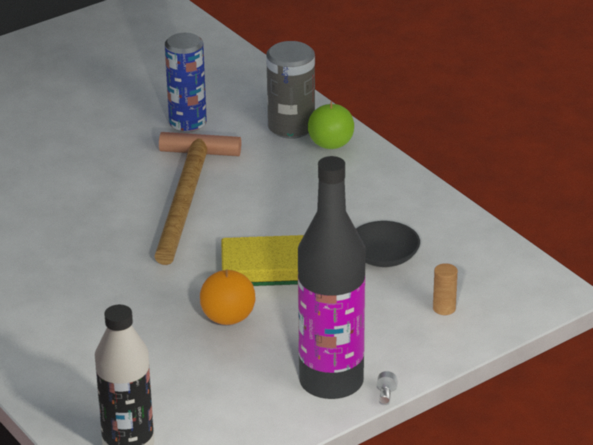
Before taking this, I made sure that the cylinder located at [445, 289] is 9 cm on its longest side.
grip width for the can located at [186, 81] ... 7 cm
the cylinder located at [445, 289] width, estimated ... 4 cm
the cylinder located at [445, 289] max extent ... 9 cm
